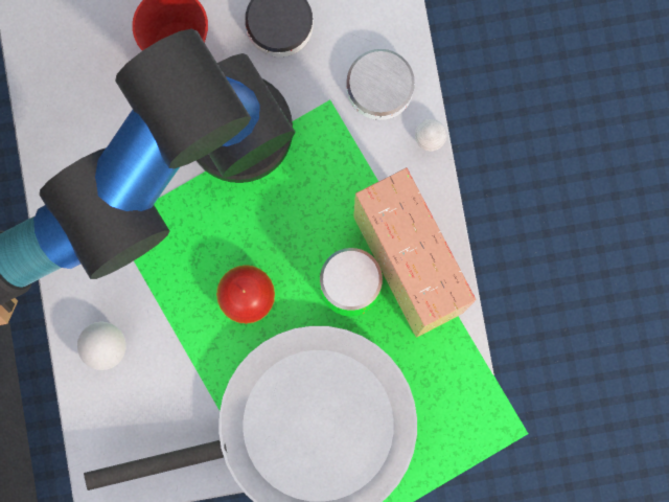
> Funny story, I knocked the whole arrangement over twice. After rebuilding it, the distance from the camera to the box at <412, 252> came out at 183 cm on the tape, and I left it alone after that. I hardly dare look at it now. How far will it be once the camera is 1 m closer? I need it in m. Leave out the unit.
0.83
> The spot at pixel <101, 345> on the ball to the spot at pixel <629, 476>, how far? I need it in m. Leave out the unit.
1.17
